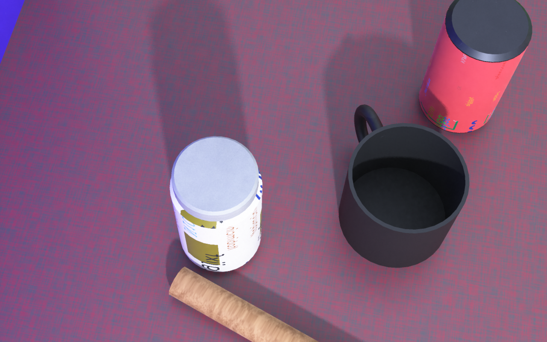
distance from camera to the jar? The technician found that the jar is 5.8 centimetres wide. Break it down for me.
Physical size = 5.8 cm (your figure)
Opposite edges: (172, 204), (261, 204)
Size in the image = 261 − 172 = 89 px
Focal length ≈ 850 px
Distance = focal length × physical size ÷ size in the image = 850 × 5.8 ÷ 89 = 55.4 cm
